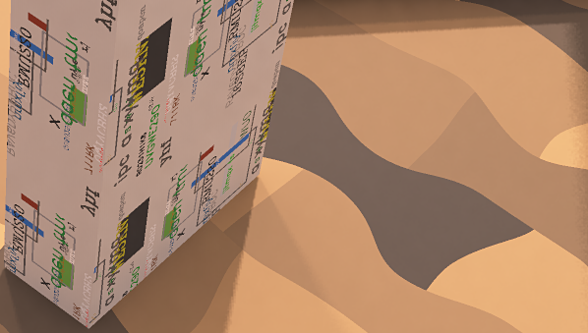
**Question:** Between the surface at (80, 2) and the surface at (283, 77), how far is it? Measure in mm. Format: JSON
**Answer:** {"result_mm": 186}

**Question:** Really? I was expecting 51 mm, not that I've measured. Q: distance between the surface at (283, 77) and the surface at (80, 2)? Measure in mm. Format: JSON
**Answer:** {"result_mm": 186}

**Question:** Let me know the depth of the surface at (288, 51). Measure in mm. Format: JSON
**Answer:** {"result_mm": 621}

